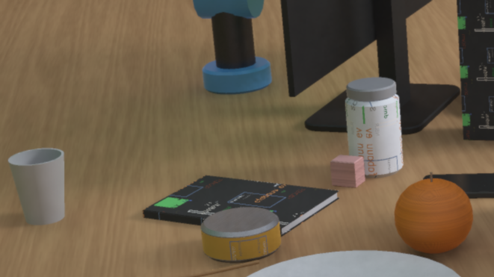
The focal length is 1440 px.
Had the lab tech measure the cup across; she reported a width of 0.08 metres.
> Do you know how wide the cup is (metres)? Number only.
0.08
